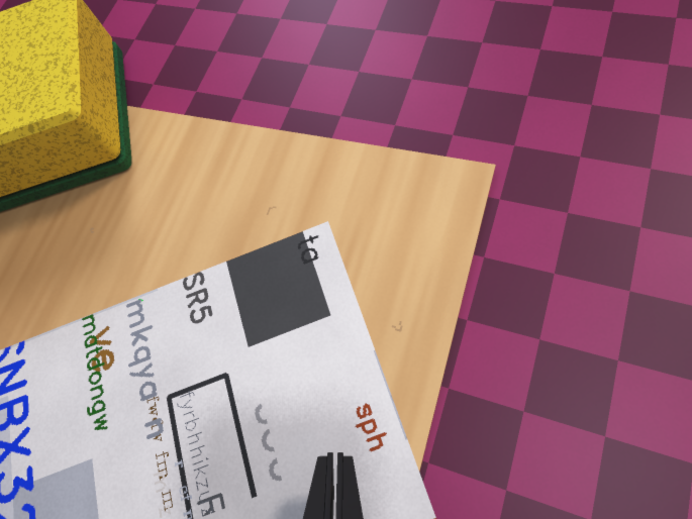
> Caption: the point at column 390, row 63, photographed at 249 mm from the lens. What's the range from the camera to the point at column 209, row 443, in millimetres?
About 195 mm.
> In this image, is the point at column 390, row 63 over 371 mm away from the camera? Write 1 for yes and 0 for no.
0
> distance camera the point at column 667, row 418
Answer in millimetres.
About 172 mm.
